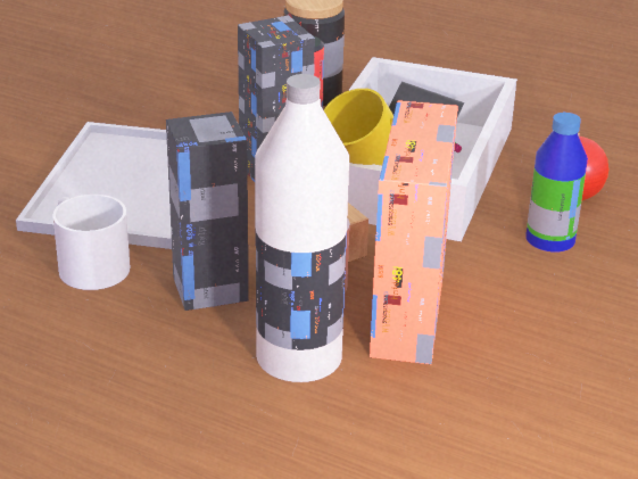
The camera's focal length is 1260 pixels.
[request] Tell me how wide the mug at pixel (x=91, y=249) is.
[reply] Roughly 7.8 cm
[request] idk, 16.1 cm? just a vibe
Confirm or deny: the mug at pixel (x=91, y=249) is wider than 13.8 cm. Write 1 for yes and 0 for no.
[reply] 0
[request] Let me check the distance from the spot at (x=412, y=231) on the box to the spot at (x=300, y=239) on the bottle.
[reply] Roughly 11.3 cm
